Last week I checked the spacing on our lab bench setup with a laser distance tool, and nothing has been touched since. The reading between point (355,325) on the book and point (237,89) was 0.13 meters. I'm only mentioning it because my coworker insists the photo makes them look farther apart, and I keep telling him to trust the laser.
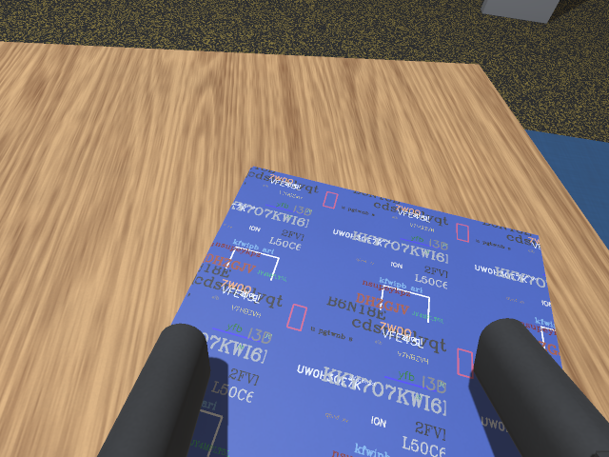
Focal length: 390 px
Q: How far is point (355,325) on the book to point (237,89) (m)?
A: 0.13
